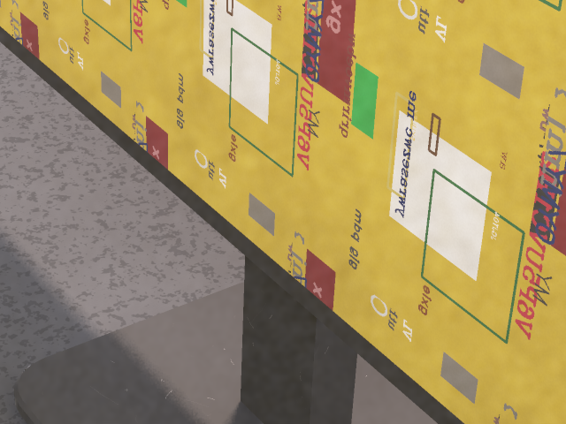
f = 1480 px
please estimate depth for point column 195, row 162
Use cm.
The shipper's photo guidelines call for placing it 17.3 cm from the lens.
66.5
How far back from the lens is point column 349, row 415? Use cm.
68.6
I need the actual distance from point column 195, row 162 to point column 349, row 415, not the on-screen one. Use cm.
13.9
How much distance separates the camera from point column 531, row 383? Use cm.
50.9
